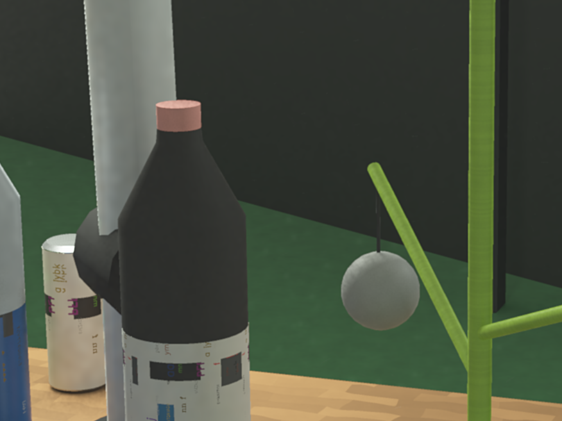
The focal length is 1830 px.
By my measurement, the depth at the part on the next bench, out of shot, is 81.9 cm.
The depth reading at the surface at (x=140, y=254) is 122.6 cm.
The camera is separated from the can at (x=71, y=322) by 158.8 cm.
